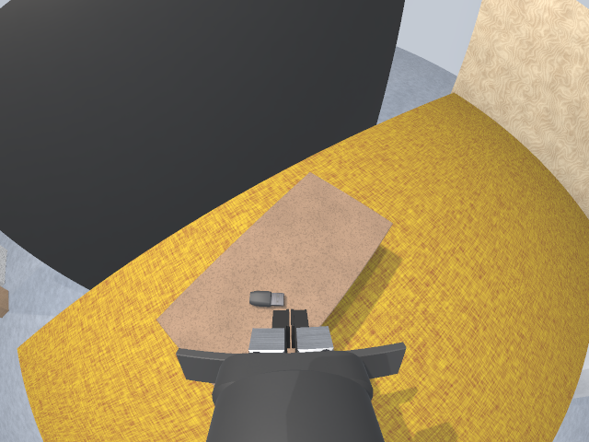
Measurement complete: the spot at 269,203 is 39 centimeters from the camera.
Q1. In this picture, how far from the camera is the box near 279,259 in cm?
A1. 24.3

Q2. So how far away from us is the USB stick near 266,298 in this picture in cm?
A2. 21

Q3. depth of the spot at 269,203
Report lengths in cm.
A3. 39

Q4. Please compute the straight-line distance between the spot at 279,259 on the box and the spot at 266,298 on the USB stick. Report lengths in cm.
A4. 4.7

